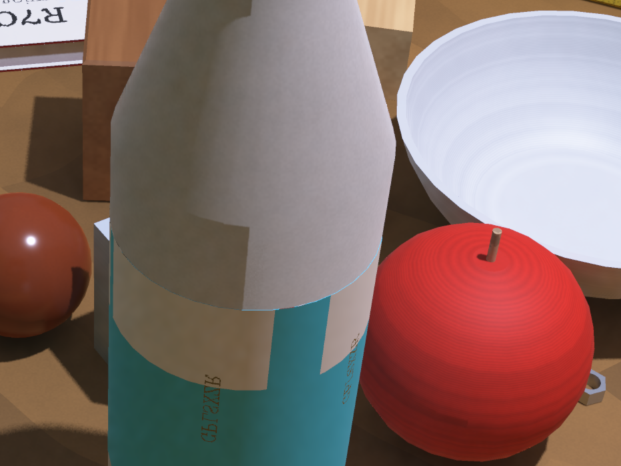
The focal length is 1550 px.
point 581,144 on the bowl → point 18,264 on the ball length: 21.8 centimetres
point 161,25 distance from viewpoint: 30.5 centimetres
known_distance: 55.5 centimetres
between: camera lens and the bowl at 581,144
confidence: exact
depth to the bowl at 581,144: 55.5 centimetres
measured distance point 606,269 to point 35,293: 16.5 centimetres
